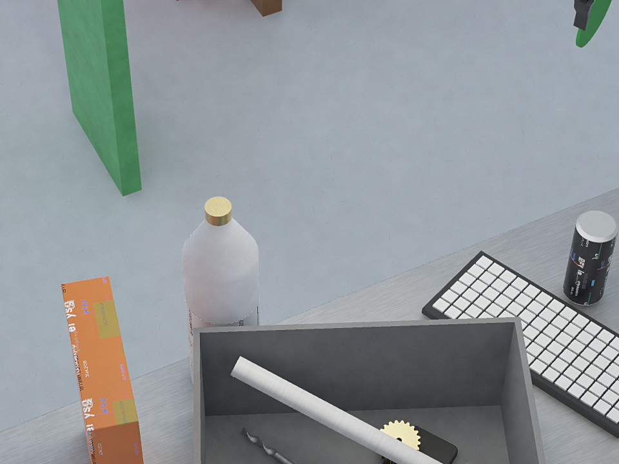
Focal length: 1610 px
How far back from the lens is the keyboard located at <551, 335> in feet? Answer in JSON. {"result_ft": 6.7}
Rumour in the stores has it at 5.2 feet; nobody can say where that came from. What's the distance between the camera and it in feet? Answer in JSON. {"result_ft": 6.7}
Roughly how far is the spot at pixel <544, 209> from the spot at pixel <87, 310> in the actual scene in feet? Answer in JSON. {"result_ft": 5.6}
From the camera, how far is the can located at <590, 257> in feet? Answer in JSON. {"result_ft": 6.6}
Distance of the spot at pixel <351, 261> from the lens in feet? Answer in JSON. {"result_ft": 10.4}
